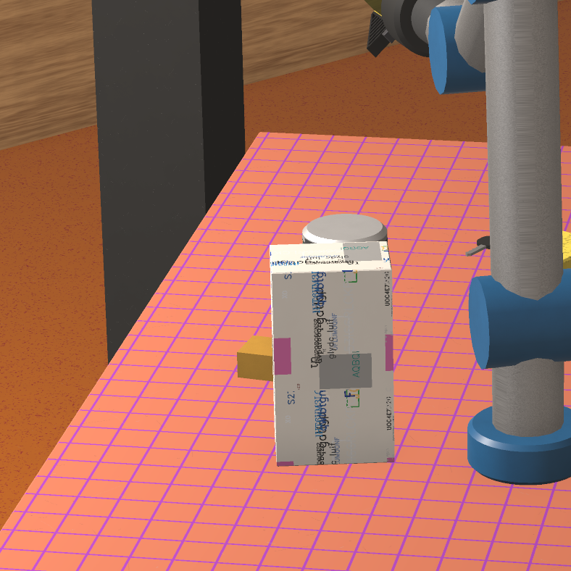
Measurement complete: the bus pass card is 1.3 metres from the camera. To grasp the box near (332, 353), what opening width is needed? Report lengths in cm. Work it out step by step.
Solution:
Distance ≈ 286.3 cm
Opposite edges: (272, 355), (393, 352)
Apparent size = √((393 − 272)² + (355 − 352)²) = 121 px
Focal length ≈ 3560 px
True size = distance × apparent size ÷ focal length = 286.3 × 121 ÷ 3560 = 9.7 cm
